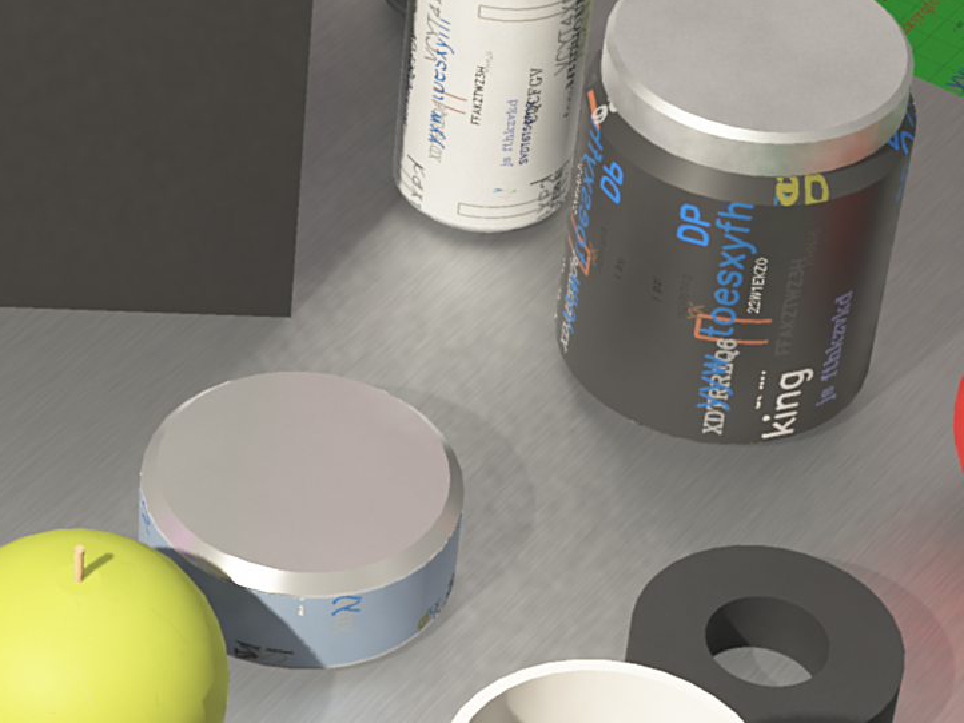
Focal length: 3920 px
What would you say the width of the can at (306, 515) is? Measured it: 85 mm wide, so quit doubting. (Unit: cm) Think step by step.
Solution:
Real size ≈ 8.5 cm (from the question)
No estimate is needed, so the answer is 8.5 cm.
